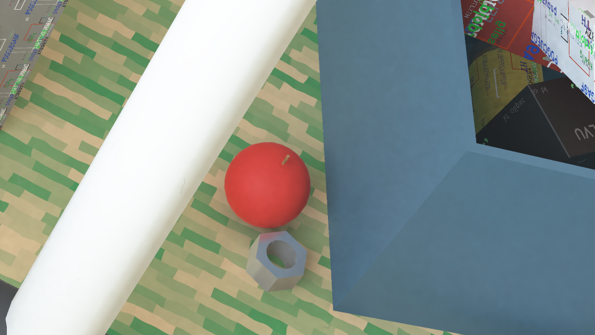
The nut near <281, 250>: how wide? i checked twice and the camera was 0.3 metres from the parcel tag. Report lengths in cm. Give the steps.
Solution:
Distance from the camera ≈ 150.1 cm
Endpoints: (255, 241), (297, 282)
Size in the image = sqrt((297 - 255)^2 + (282 - 241)^2) = 59 px
Focal length ≈ 2030 px
Actual size = distance from the camera * size in the image / focal length = 150.1 * 59 / 2030 = 4.4 cm
